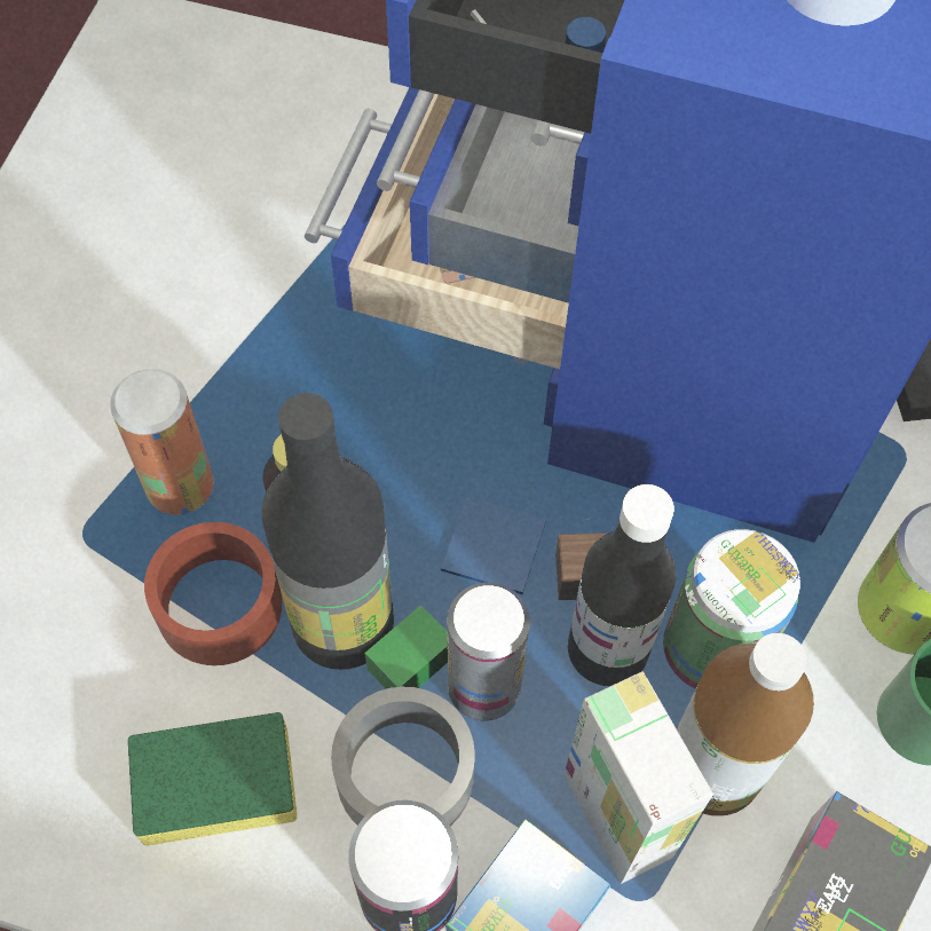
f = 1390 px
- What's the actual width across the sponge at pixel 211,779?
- Approximately 75 millimetres.
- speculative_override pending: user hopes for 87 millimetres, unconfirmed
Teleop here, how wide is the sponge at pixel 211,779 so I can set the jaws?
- Just about 75 millimetres.
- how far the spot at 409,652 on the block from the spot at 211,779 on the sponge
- That's roughly 161 millimetres.
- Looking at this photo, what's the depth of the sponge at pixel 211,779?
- It's roughly 940 millimetres from the lens.
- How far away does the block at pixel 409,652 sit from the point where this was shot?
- 981 millimetres, roughly.
